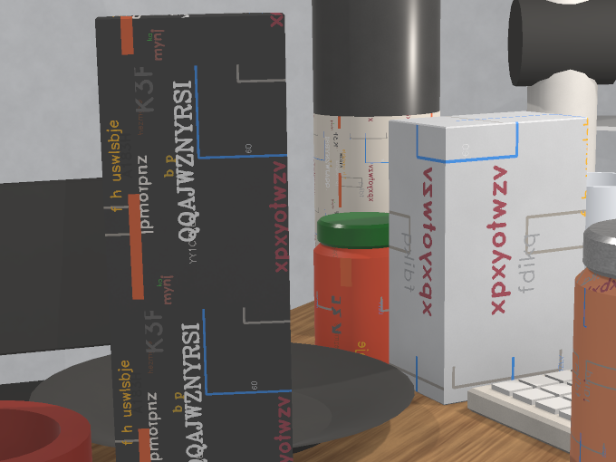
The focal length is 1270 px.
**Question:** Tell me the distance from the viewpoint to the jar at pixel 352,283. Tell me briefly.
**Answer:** 787 millimetres from the camera.

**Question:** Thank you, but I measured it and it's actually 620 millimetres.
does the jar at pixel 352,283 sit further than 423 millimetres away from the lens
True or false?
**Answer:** true

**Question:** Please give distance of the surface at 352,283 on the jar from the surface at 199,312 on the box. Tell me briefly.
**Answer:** It comes to 289 millimetres.

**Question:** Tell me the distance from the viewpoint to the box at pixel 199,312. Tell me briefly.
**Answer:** That's 336 millimetres.

